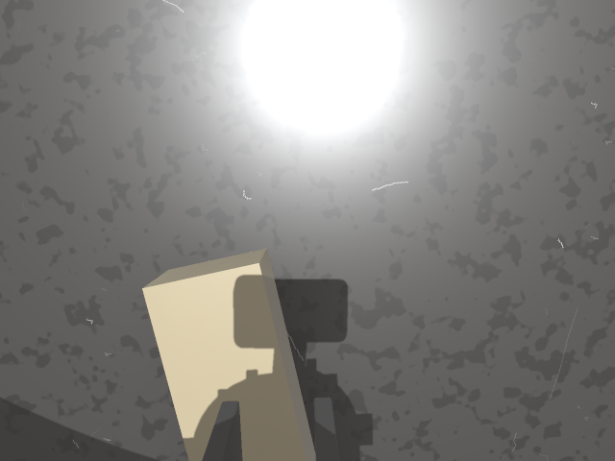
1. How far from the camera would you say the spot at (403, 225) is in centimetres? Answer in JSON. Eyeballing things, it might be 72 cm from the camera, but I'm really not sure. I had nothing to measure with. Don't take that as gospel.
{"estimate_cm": 24.6}
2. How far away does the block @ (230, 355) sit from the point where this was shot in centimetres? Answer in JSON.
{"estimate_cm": 21.4}
